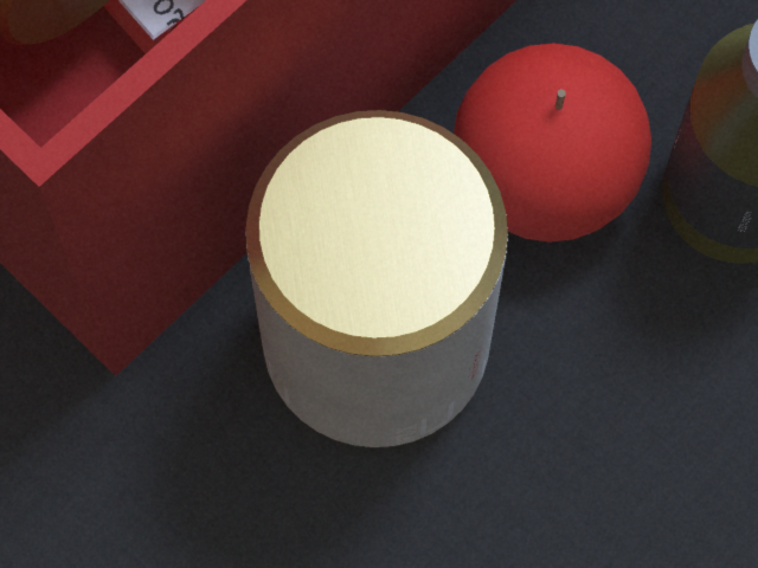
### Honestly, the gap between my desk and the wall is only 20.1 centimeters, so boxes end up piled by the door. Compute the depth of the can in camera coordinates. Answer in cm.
It's about 60 centimeters away.

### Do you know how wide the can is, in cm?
Approximately 7.1 centimeters.

